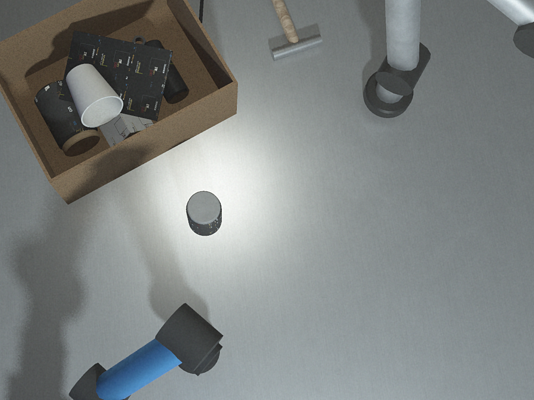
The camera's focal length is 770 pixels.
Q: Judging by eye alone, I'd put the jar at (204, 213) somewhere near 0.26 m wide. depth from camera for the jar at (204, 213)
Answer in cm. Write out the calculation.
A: True size ~ 6.6 cm
Edge pixels: (186, 213), (221, 213)
Apparent size = 221 - 186 = 35 px
Depth = focal length * true size / apparent size = 770 * 6.6 / 35 = 145.2 cm
